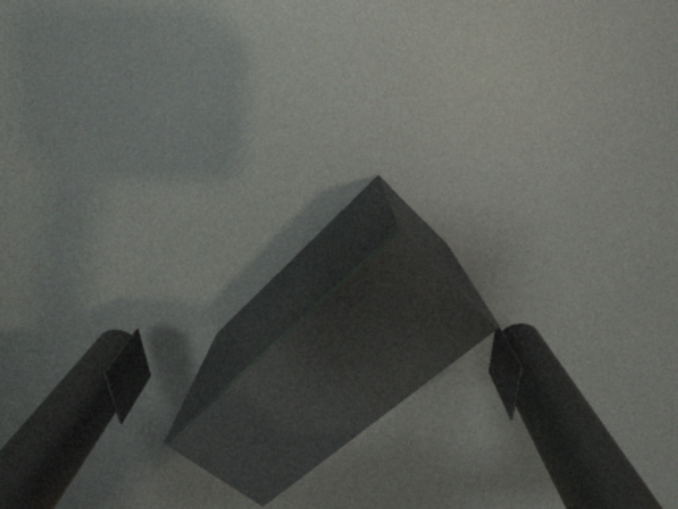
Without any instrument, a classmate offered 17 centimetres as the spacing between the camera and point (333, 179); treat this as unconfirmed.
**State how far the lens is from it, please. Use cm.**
about 13.6 centimetres

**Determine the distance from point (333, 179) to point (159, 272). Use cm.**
about 6.9 centimetres

